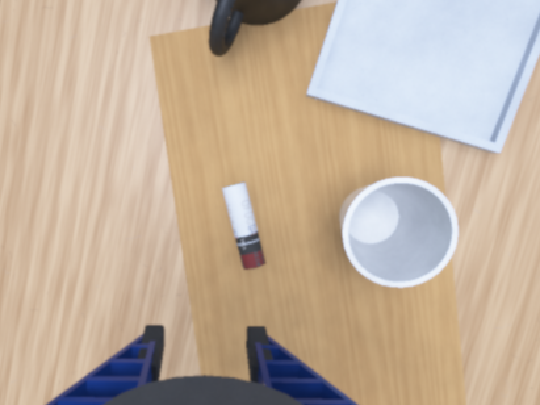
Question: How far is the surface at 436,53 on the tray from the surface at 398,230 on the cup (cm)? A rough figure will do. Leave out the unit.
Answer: 13

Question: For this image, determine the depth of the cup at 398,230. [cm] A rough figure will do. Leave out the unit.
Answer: 37

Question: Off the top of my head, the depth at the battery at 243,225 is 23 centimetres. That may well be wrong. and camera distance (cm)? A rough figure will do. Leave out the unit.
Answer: 37

